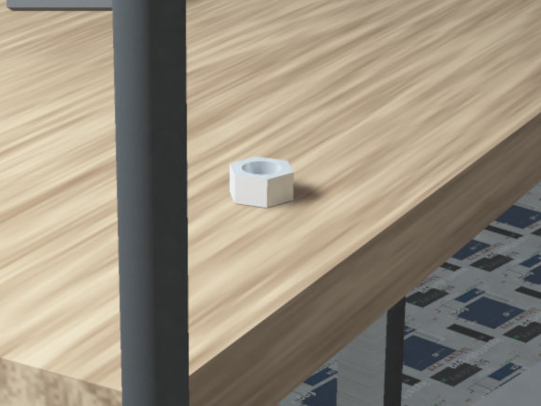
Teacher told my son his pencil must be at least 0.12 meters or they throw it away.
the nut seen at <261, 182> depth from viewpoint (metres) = 0.27
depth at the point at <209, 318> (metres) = 0.23
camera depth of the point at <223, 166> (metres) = 0.29
